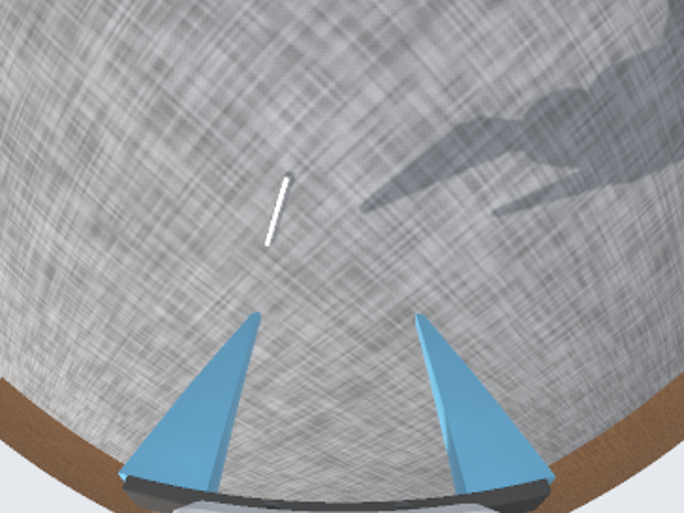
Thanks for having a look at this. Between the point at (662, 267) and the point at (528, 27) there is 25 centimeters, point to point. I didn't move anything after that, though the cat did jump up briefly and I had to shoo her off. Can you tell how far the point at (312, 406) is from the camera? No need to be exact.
32 centimeters
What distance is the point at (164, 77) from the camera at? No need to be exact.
18 centimeters
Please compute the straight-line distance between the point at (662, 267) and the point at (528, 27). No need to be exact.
25 centimeters
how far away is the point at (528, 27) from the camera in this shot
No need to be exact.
17 centimeters
